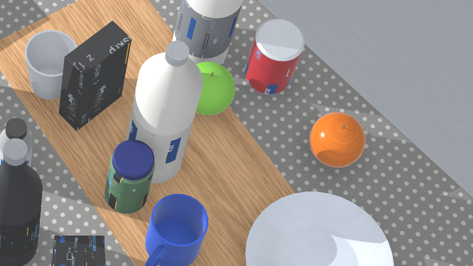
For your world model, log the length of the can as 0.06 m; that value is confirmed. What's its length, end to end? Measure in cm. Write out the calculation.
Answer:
True span = 6.0 cm, as given
Answer: 6.0 cm
